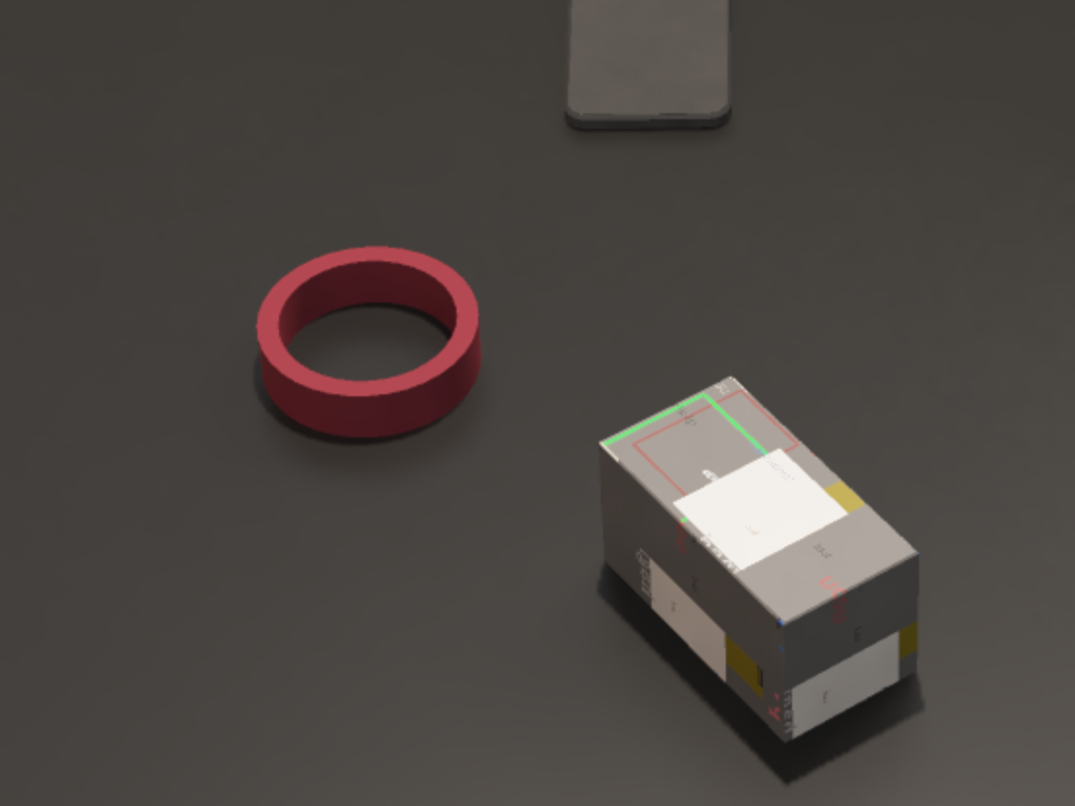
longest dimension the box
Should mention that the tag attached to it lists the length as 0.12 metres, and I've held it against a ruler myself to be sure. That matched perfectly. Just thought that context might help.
0.12 metres
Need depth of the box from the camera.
1.45 metres
